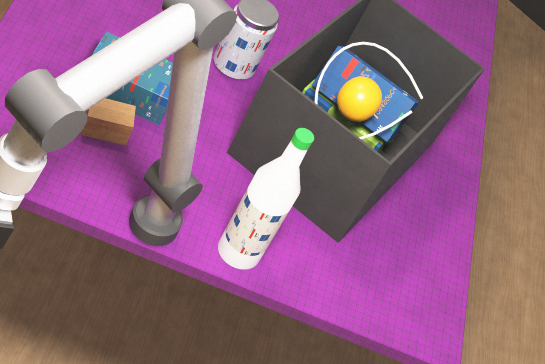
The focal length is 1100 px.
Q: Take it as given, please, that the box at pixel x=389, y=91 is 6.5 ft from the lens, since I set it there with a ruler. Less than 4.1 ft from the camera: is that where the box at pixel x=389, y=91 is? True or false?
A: False
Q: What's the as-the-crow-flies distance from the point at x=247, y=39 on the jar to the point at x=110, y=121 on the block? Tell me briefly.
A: 1.1 ft
